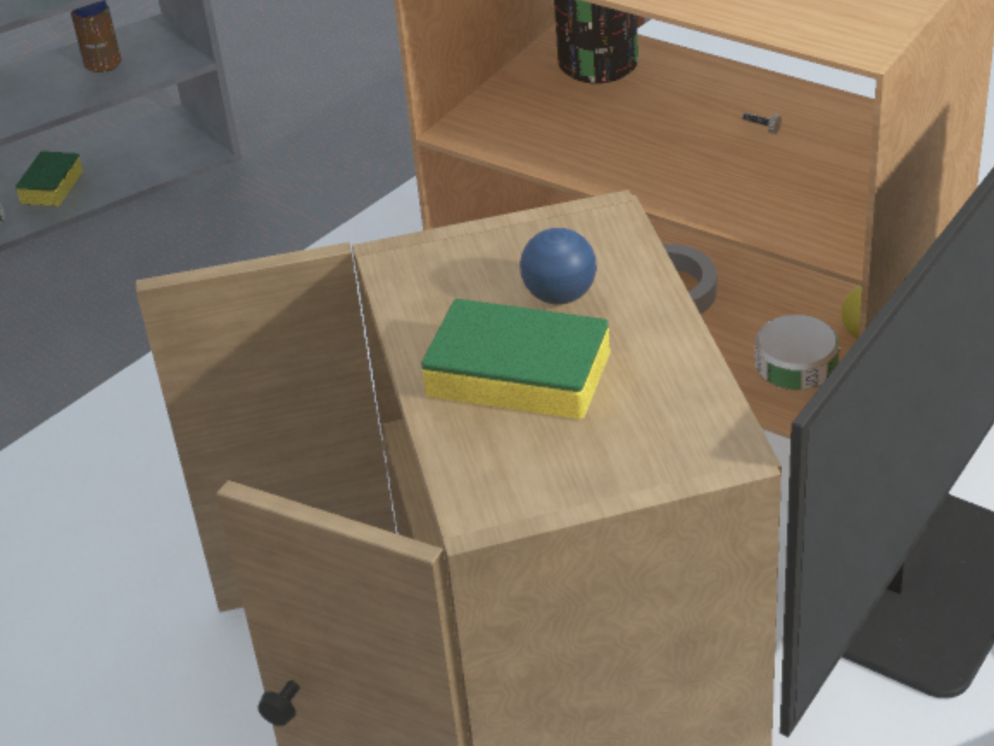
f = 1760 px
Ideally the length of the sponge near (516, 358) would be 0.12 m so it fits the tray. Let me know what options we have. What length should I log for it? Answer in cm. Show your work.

Depth ≈ 121.8 cm
Endpoints: (431, 345), (601, 370)
Size in the image = √((601 - 431)² + (370 - 345)²) = 172 px
Real size = depth · size in the image / focal length = 121.8 · 172 / 1760 = 11.9 cm
